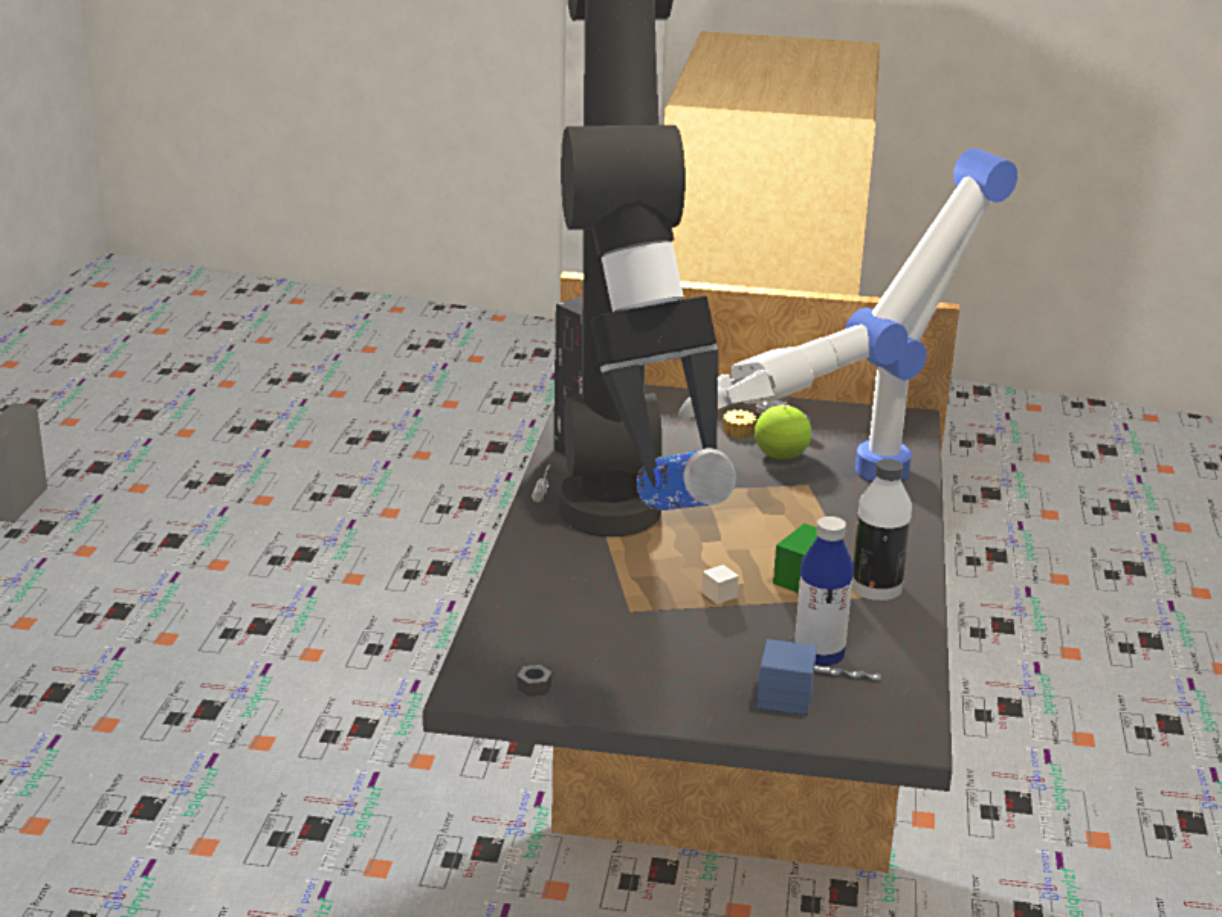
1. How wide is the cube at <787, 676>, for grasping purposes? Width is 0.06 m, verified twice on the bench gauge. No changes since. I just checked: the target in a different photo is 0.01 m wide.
0.06 m
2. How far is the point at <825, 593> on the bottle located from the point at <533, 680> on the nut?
0.34 m
